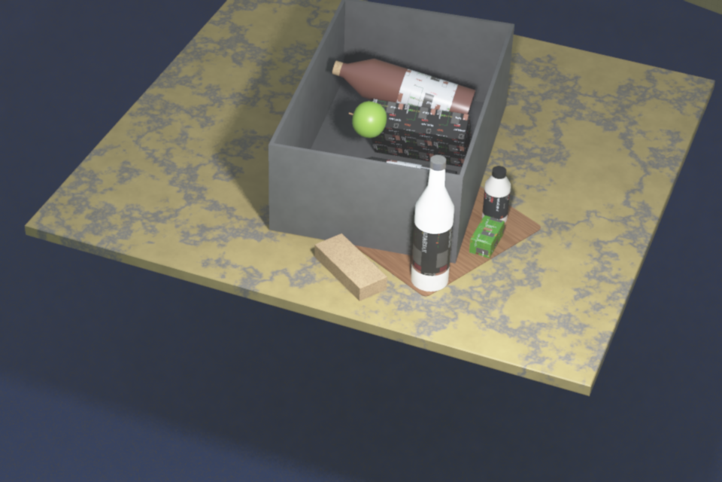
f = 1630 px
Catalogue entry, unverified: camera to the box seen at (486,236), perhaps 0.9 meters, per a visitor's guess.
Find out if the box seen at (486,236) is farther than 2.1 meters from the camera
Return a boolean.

True

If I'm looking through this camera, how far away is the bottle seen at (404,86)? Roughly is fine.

~3.5 meters.

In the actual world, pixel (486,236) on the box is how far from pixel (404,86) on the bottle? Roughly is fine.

~0.4 meters.

